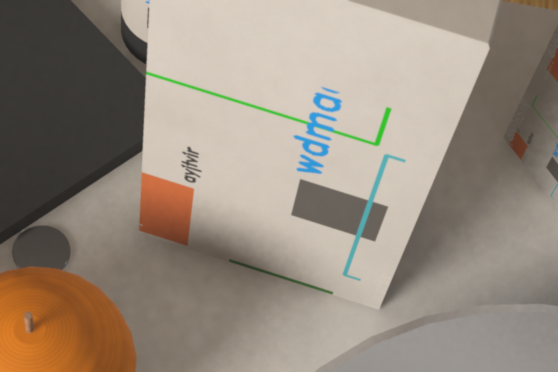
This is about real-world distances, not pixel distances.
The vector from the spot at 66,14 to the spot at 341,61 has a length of 19.5 centimetres.
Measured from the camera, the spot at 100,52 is 52 centimetres away.
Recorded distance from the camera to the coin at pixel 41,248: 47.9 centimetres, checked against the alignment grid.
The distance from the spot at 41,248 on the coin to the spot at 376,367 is 13.5 centimetres.
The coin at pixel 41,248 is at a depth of 47.9 centimetres.
